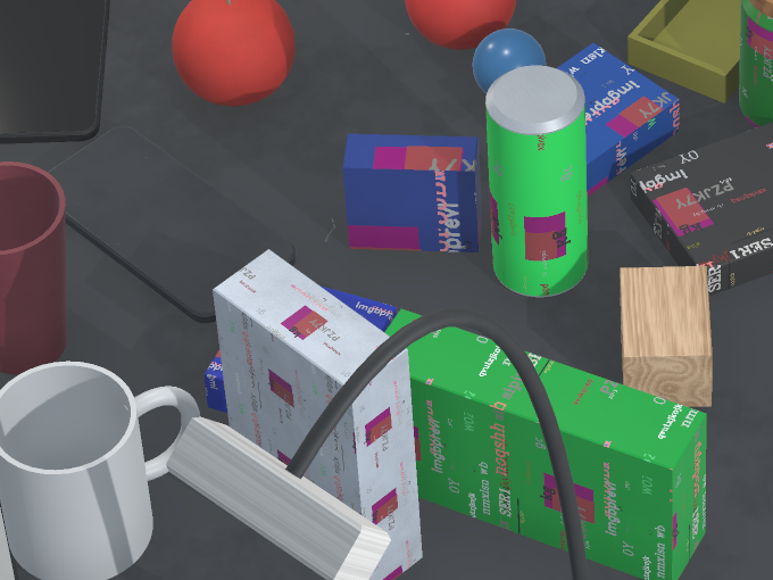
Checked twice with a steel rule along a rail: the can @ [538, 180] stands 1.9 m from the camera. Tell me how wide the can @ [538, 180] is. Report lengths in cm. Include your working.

Depth = 190.0 cm (your figure)
Endpoints: (489, 181), (586, 179)
Size in pixels = sqrt((586 - 489)**2 + (181 - 179)**2) = 97 px
Focal length ~ 3770 px
True size = depth * size in pixels / focal length = 190.0 * 97 / 3770 = 4.9 cm
